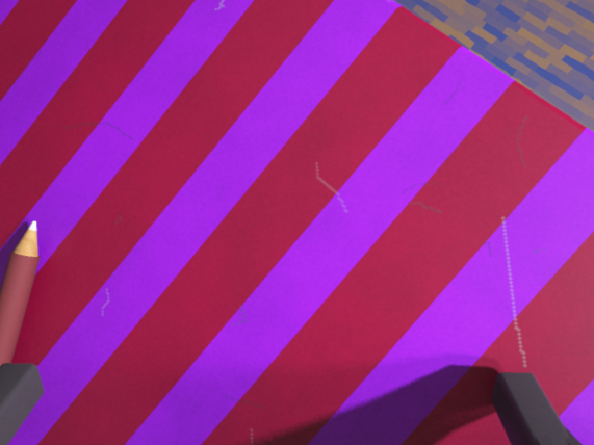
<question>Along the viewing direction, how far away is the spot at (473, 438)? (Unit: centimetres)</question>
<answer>11.8 centimeters</answer>
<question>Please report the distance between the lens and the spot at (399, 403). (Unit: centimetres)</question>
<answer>12.4 centimeters</answer>
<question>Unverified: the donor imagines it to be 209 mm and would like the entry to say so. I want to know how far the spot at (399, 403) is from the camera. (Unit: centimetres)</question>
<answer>12.4 centimeters</answer>
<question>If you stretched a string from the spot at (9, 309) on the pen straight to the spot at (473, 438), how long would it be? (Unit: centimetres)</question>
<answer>13.9 centimeters</answer>
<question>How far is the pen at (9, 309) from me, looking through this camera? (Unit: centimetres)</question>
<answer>15 centimeters</answer>
